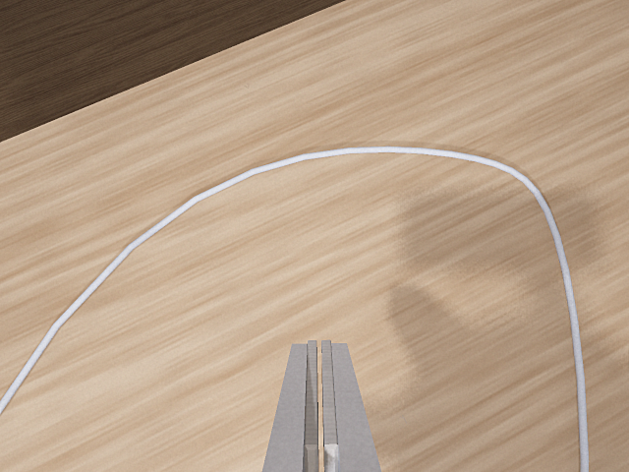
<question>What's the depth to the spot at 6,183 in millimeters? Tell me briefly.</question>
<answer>The distance between the lens and the spot at 6,183 is 260mm.</answer>
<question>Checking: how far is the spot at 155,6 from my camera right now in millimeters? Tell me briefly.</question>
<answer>The z-distance from the camera to the spot at 155,6 is 1289mm.</answer>
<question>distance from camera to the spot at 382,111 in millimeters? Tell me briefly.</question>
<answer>Along the camera's viewing axis, the spot at 382,111 is 273mm out.</answer>
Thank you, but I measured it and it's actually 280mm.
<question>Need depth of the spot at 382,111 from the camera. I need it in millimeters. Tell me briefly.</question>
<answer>Relative to the camera, the spot at 382,111 sits at a depth of 280mm.</answer>
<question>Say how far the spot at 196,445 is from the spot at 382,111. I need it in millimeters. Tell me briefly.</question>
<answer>The 3D distance between the spot at 196,445 and the spot at 382,111 comes to 224mm.</answer>
